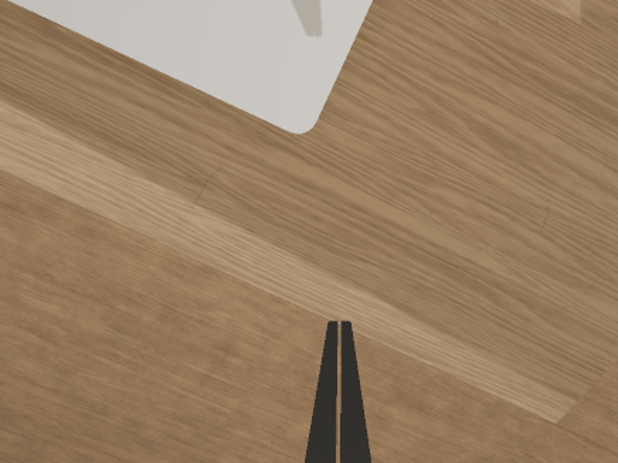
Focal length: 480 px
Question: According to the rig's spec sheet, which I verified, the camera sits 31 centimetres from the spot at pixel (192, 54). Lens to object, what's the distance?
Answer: 31 centimetres

